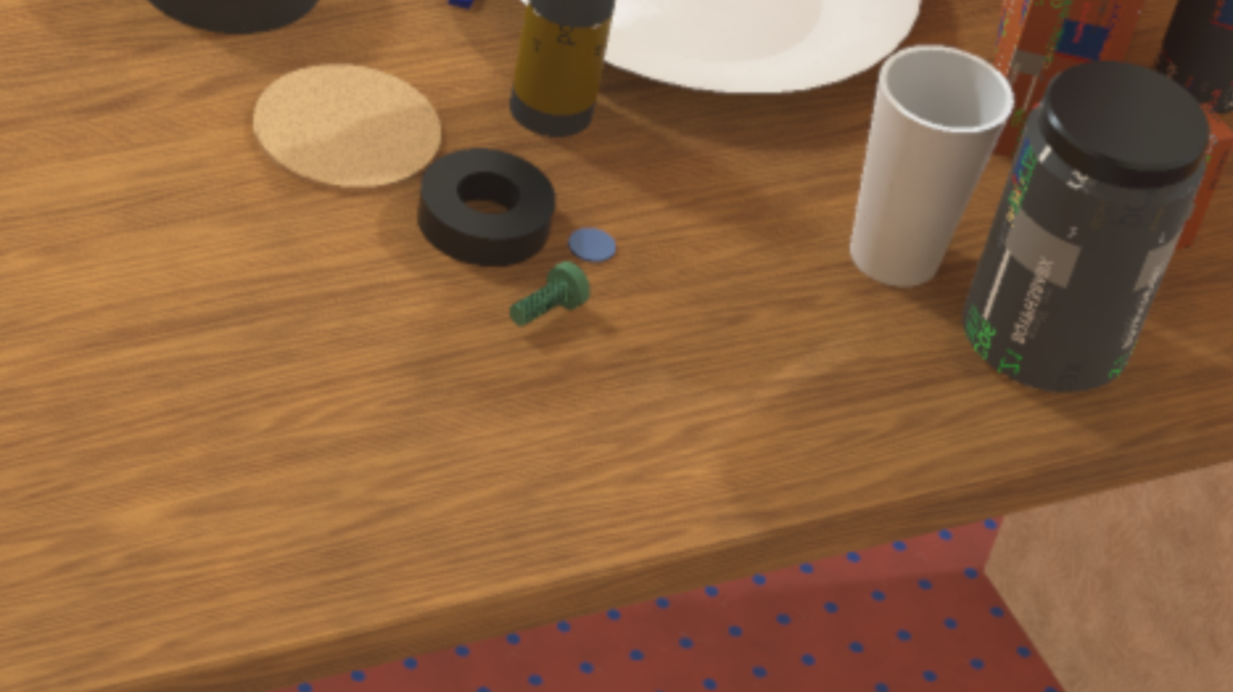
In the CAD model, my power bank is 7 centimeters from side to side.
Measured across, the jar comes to 8 centimeters.
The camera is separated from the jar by 135 centimeters.
